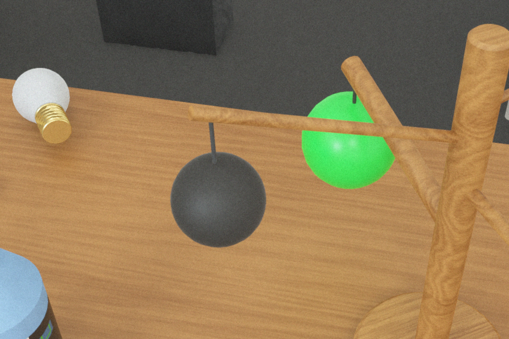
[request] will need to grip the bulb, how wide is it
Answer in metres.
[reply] 0.045 metres.
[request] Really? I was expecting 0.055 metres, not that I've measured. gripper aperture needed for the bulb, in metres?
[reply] 0.045 metres.
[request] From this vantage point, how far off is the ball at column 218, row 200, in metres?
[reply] 0.344 metres.
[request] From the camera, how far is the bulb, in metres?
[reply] 0.692 metres.
